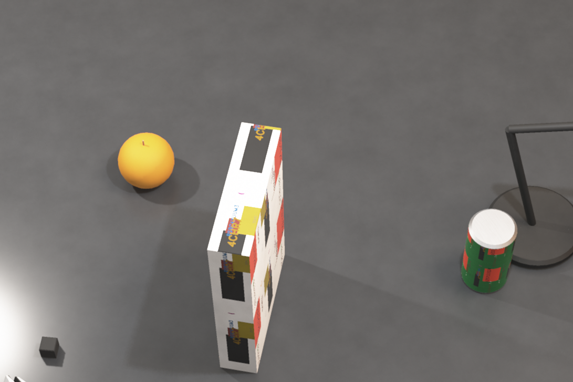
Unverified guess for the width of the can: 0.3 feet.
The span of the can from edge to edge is 0.2 feet.
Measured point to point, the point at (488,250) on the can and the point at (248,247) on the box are 1.3 feet apart.
